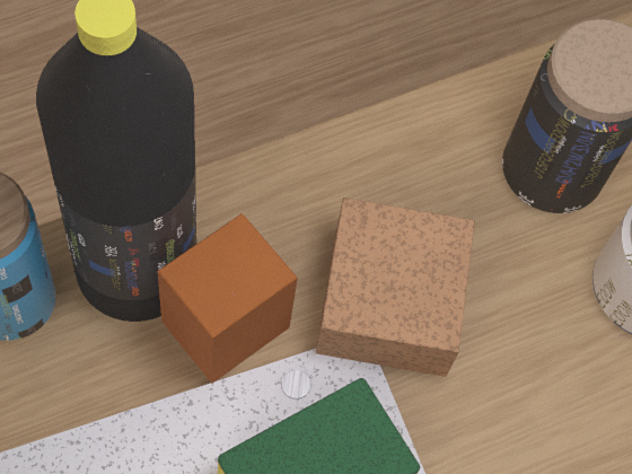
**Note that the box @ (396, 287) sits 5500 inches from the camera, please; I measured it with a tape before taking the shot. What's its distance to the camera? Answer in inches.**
About 34.8 inches, going by the photo. Is 5500 inches a typo?

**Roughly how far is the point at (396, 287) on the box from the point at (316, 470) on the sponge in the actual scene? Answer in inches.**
Approx. 5.4 inches

